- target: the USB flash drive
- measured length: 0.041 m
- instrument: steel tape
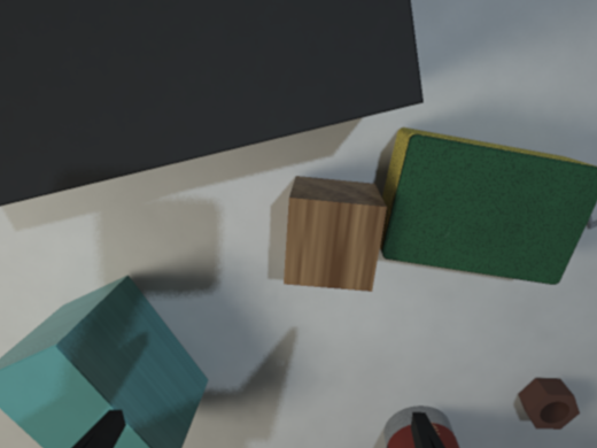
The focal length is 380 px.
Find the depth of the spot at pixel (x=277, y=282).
0.243 m
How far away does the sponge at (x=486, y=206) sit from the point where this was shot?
0.179 m
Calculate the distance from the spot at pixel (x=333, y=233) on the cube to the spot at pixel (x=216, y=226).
0.084 m
